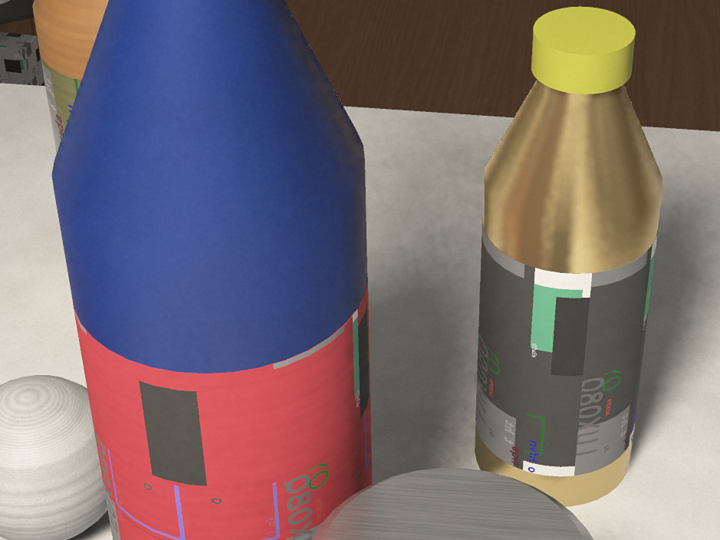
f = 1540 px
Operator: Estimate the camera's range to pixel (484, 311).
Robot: 51 centimeters
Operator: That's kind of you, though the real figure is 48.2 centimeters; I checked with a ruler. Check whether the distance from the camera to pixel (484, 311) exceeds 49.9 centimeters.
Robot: No
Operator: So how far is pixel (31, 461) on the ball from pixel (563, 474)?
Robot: 16.8 centimeters
